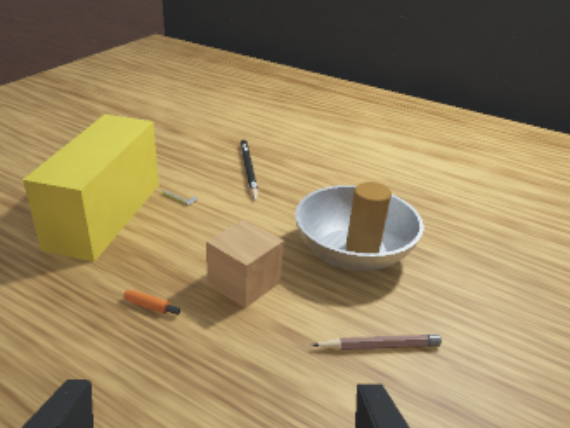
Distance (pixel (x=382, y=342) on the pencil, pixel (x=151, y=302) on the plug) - 17 cm
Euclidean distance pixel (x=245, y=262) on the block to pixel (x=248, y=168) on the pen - 21 cm
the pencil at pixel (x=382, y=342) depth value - 39 cm
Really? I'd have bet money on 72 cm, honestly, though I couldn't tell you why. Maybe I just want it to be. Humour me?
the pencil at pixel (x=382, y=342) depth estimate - 39 cm
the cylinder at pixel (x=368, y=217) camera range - 45 cm
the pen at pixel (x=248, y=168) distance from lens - 59 cm
